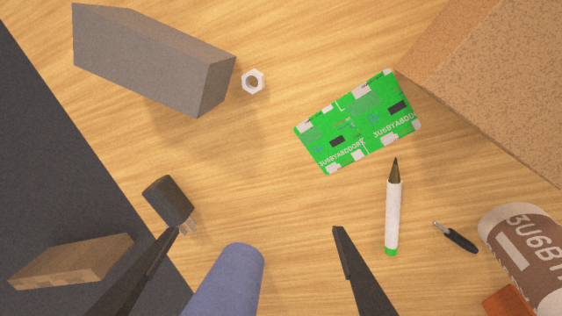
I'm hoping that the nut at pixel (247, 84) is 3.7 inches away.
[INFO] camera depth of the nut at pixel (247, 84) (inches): 7.8
